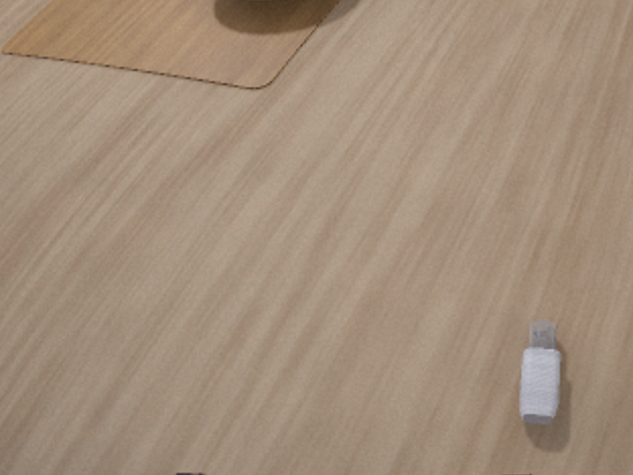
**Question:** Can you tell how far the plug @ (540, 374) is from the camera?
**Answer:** approx. 26.2 centimetres

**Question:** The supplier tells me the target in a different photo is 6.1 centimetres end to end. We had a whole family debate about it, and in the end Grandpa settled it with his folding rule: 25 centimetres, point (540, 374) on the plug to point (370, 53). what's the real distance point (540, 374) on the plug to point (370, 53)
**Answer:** 25 centimetres

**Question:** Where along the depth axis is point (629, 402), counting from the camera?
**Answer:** approx. 24.9 centimetres

